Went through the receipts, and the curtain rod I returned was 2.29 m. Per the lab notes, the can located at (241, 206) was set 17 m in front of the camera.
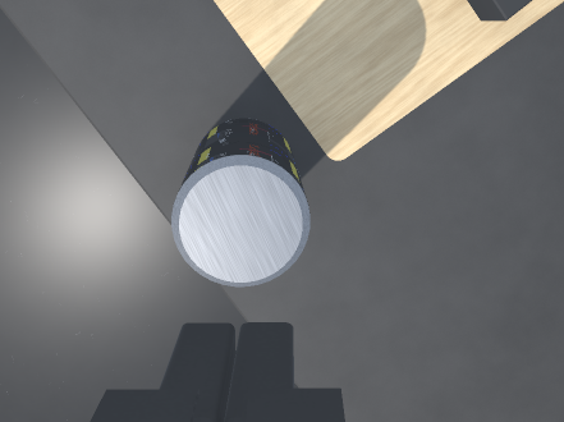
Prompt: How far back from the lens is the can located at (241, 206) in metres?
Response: 17 m can't be right. It looks like about 0.29 m.

